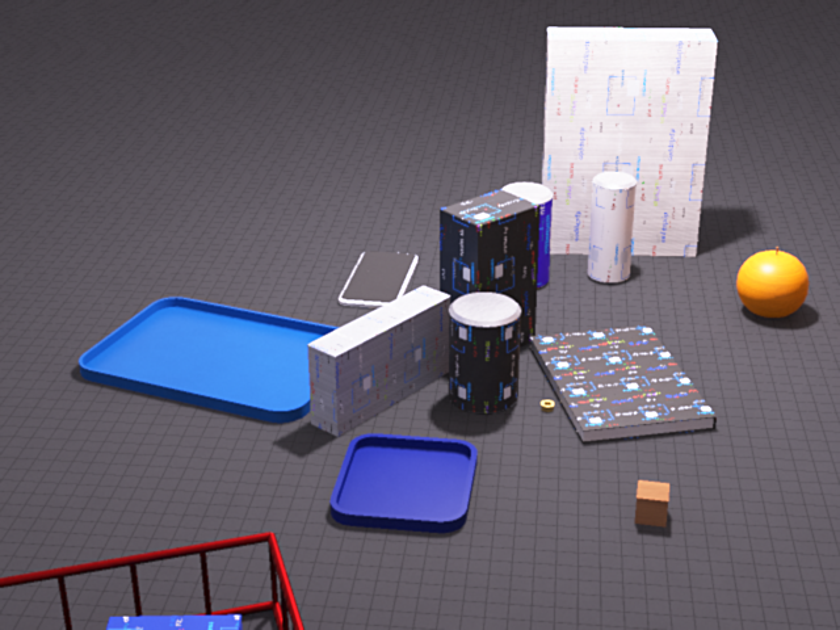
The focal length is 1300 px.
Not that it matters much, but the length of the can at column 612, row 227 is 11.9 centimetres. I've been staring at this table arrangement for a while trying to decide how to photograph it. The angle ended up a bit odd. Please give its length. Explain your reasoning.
Actual span = 11.9 cm (from the question)
So the length is 11.9 cm.
